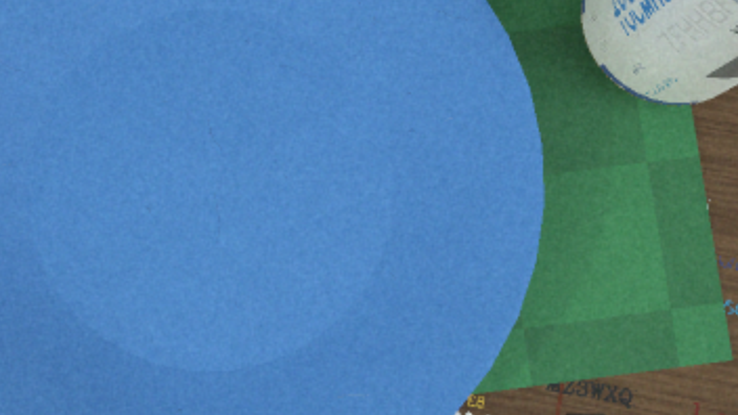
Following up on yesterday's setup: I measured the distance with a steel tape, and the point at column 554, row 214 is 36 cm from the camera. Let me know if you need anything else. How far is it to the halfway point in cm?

18 cm

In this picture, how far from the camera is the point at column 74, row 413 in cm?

~31.9 cm

